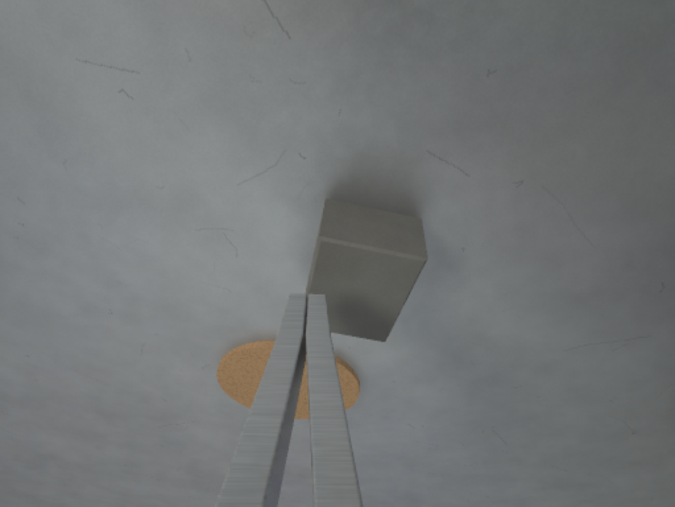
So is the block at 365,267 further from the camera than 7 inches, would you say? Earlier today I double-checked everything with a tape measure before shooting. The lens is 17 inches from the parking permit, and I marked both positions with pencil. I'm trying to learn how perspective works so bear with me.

No.

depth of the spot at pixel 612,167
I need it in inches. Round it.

In camera coordinates, the spot at pixel 612,167 has a depth of 5 inches.

